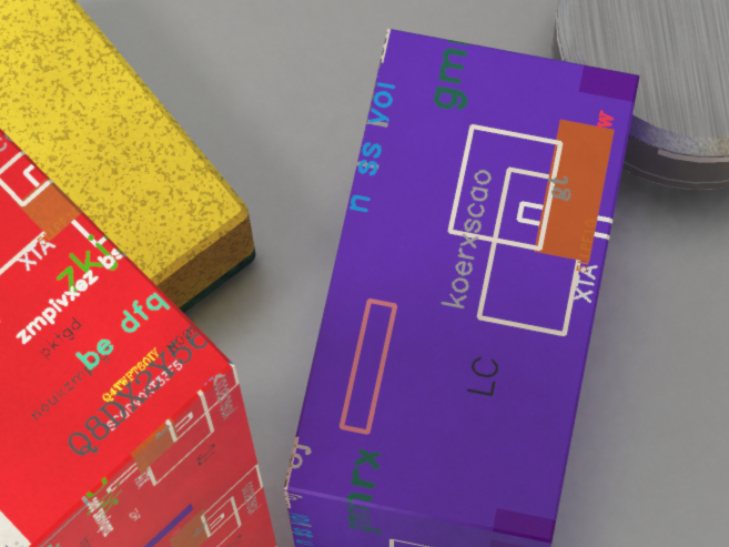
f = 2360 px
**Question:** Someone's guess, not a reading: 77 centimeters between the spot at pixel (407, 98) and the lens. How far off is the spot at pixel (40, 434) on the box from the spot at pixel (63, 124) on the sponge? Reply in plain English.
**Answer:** The distance from the spot at pixel (63, 124) on the sponge to the spot at pixel (40, 434) on the box is 22.4 centimeters.

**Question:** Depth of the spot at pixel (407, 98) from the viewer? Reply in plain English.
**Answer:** Relative to the camera, the spot at pixel (407, 98) sits at a depth of 62.4 centimeters.

